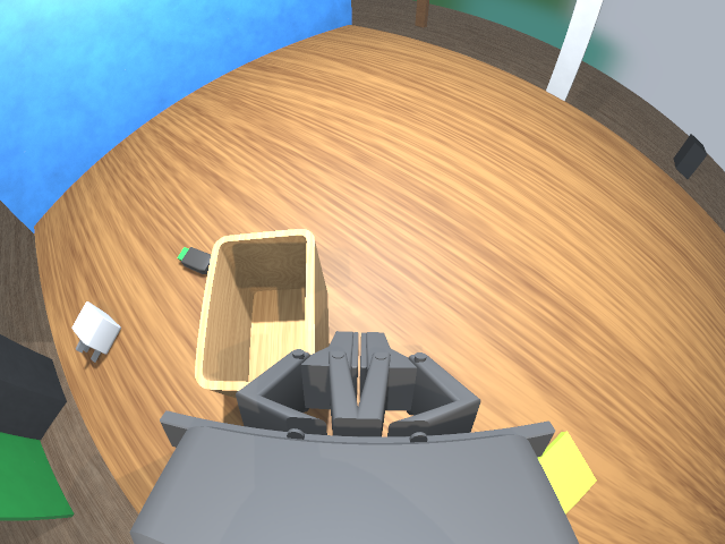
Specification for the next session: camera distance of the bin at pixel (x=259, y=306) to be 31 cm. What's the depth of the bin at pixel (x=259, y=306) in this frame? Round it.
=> 27 cm
